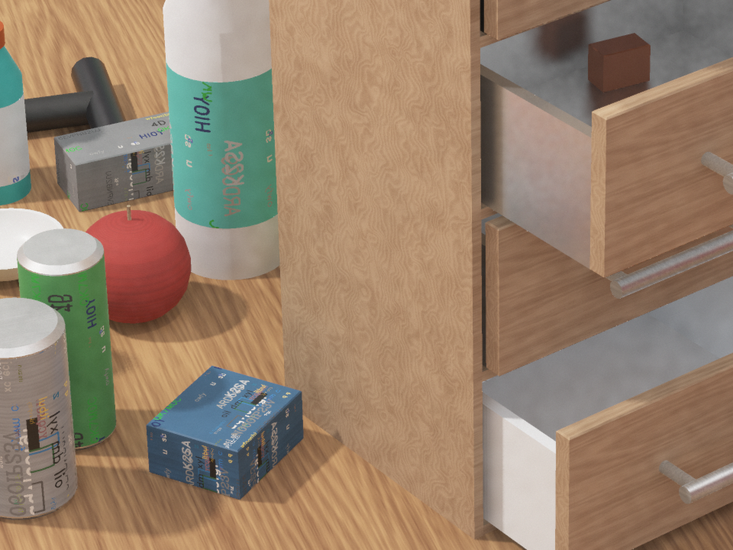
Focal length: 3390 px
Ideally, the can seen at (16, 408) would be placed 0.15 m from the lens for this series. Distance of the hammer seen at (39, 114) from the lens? 2.46 m
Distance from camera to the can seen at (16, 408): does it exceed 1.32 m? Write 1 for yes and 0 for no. 1
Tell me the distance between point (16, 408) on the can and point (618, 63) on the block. 0.41 m
